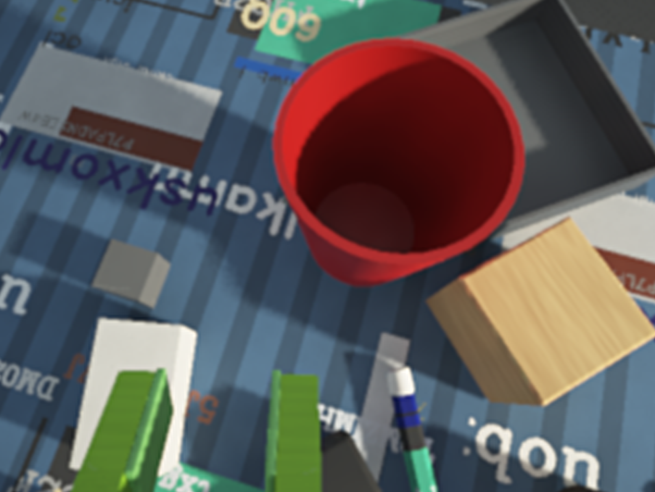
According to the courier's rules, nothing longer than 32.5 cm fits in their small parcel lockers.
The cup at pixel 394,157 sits 21.9 cm from the camera.
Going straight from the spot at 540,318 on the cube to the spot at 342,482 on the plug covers 9.6 cm.
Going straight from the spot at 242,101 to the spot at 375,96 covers 9.8 cm.
